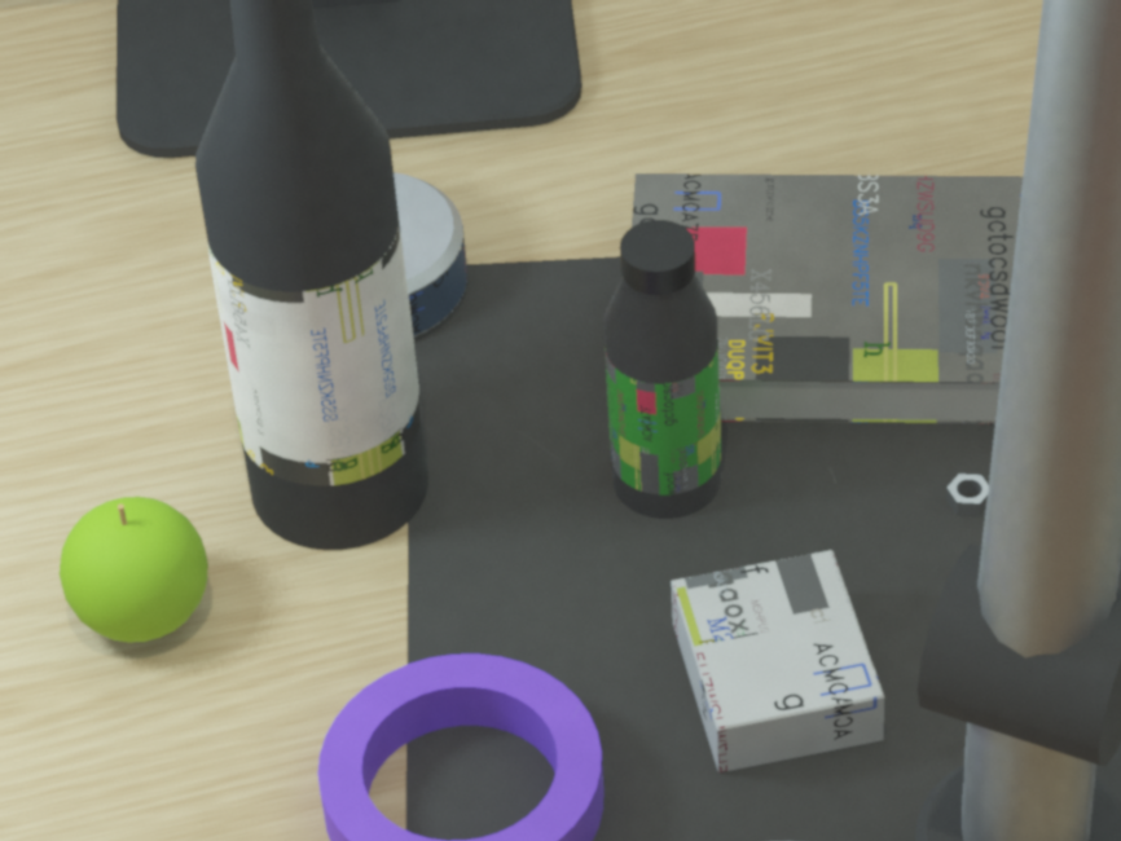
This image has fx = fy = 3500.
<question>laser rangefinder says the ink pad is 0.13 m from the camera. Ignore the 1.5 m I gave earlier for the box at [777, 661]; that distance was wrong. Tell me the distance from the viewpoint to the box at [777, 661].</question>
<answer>1.38 m</answer>
